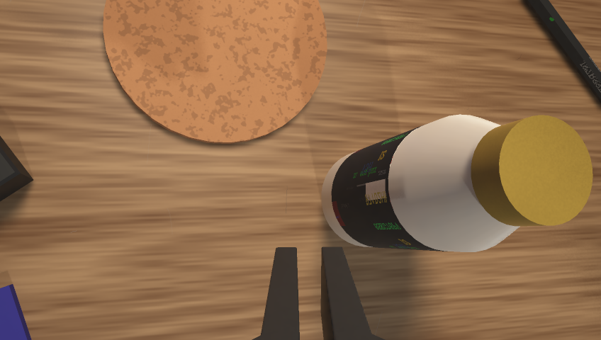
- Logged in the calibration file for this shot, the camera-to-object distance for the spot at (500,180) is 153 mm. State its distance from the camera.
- 153 mm
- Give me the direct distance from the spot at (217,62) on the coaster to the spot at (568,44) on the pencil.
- ~203 mm
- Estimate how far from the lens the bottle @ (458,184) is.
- ~172 mm
